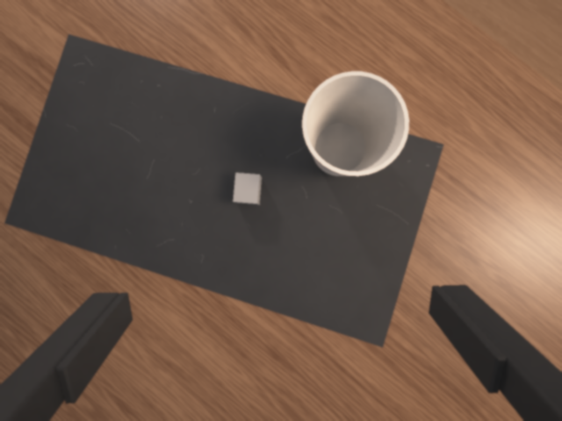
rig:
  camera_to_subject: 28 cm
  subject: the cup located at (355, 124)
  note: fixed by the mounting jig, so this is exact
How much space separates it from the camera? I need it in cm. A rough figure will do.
According to the information above, 28 cm.

